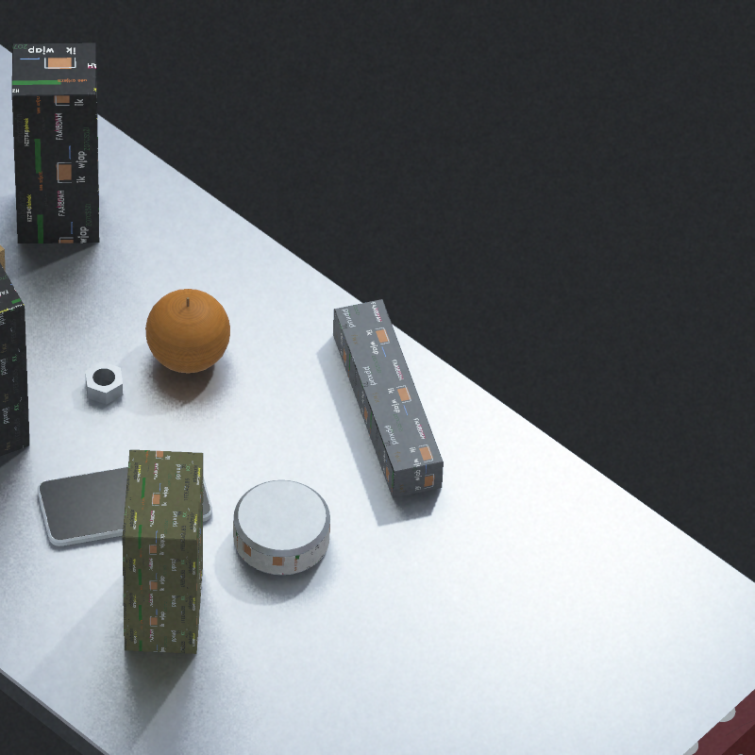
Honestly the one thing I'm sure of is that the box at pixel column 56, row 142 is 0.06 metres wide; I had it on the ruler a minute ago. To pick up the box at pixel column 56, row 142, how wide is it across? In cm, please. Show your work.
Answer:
True size = 6.0 cm (as stated)
No estimate is needed, so the answer is 6.0 cm.
